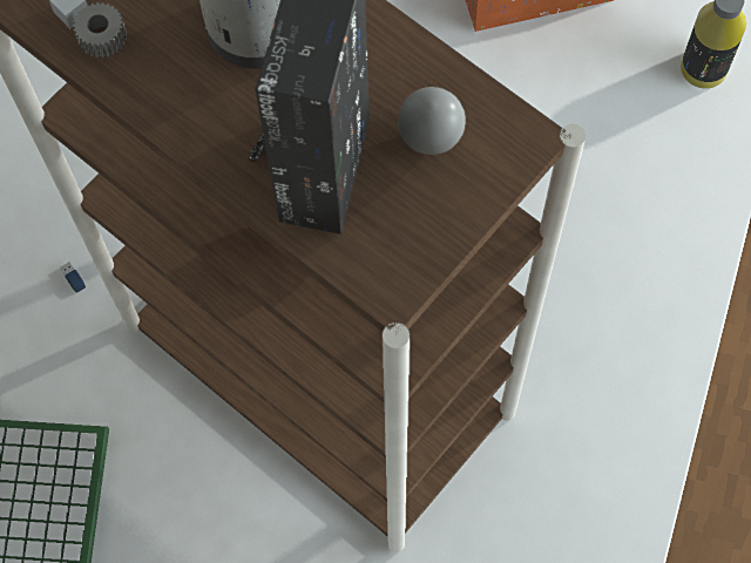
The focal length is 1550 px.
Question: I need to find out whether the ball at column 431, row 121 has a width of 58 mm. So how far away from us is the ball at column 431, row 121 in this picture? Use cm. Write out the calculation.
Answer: Real size ≈ 4.2 cm
Endpoints: (407, 144), (455, 97)
Size in pixels = √((455 - 407)² + (144 - 97)²) = 67 px
Depth = focal length · real size / size in pixels = 1550 · 4.2 / 67 = 97.2 cm
